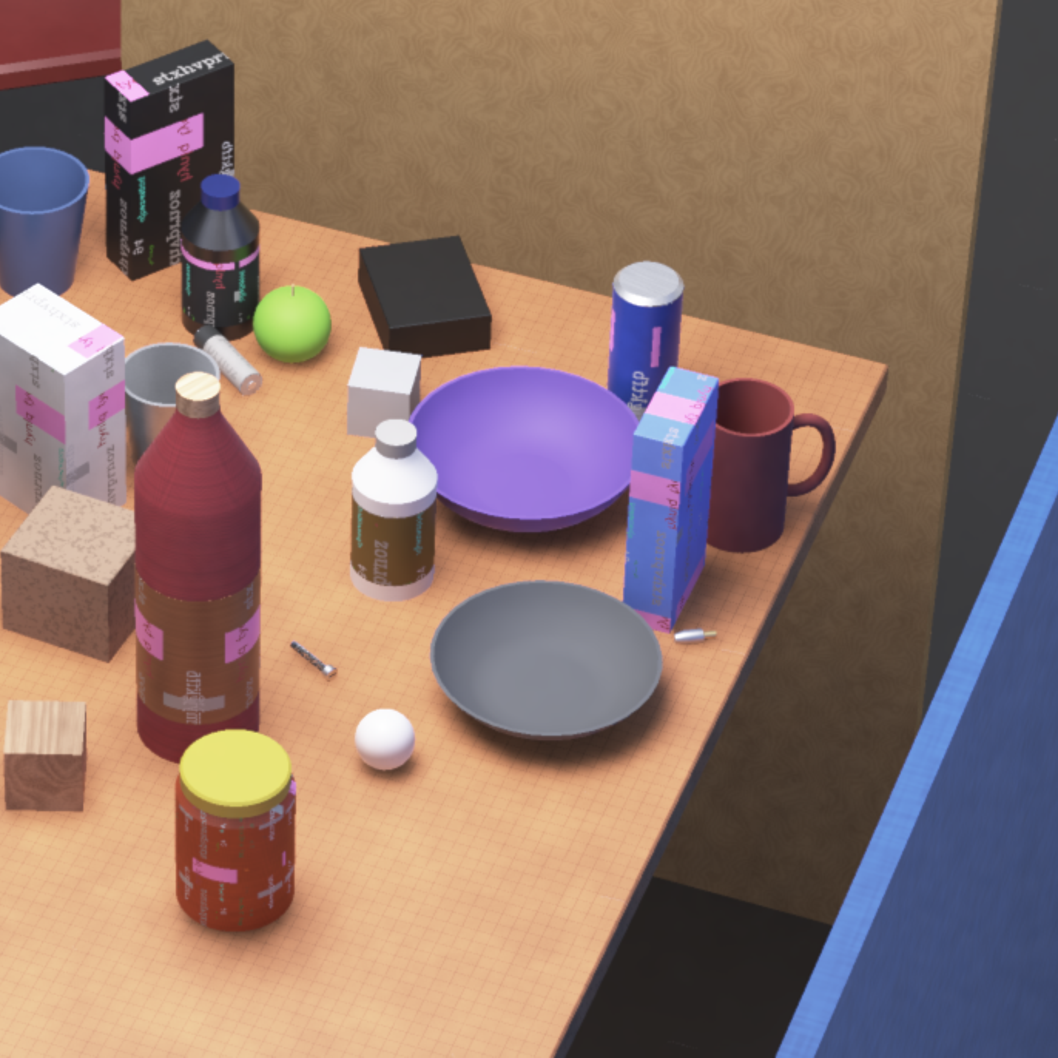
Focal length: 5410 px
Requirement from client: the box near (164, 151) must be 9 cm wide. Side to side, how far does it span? Looks like 11 cm.
